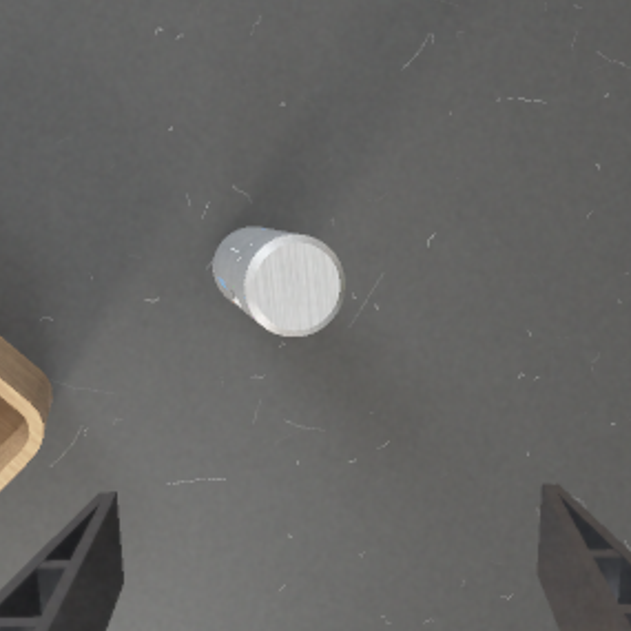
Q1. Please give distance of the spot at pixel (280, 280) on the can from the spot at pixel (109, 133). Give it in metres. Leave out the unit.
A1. 0.176

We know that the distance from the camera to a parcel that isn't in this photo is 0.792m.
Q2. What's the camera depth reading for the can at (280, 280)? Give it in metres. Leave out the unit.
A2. 0.422

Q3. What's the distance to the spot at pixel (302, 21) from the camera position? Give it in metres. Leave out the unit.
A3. 0.539

